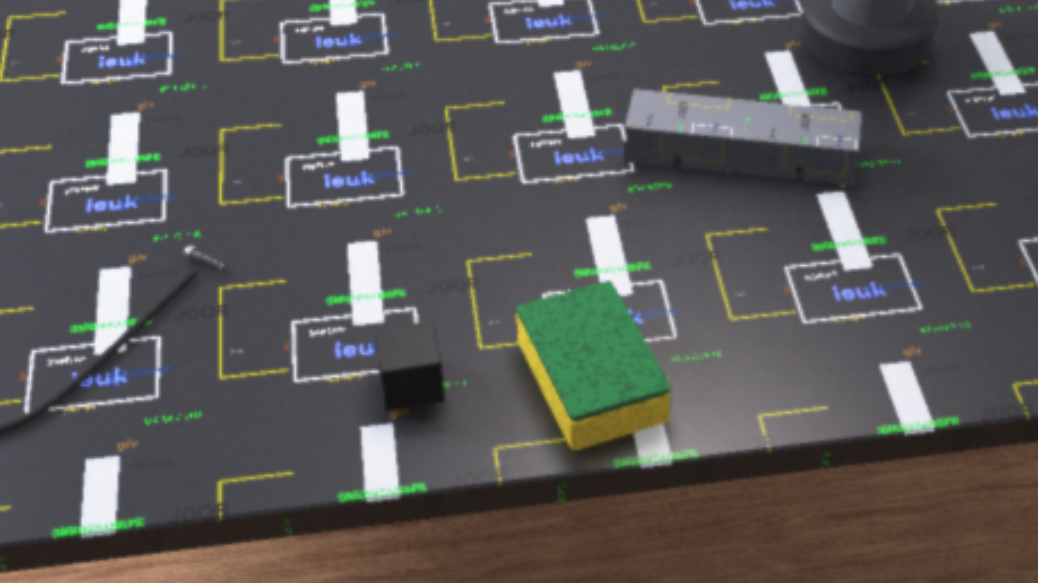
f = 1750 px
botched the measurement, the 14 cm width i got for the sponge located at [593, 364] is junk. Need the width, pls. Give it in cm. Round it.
8 cm
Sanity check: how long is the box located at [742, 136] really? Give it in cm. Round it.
18 cm
